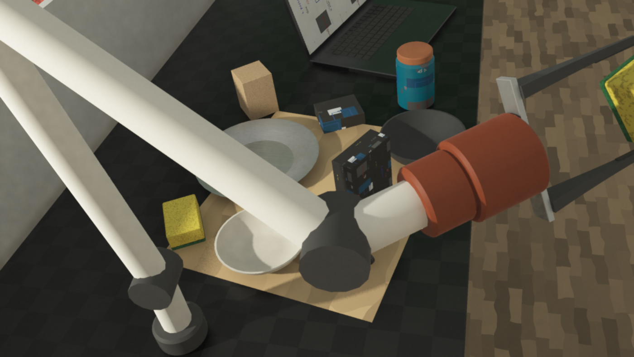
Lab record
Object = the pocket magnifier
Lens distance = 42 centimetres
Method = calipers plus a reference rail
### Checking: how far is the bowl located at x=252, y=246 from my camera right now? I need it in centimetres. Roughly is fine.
94

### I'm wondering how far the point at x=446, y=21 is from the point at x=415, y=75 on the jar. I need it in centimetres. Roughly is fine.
38

